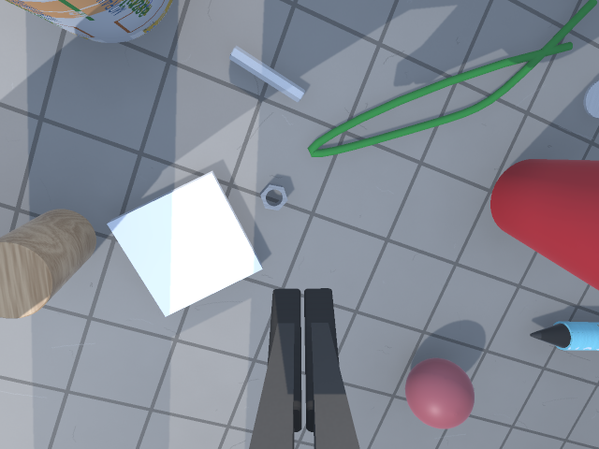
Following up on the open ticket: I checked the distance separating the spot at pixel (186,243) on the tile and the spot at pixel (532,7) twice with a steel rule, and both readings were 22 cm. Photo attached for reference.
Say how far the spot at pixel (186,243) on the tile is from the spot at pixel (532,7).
22 cm

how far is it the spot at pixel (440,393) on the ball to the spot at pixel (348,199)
11.9 cm

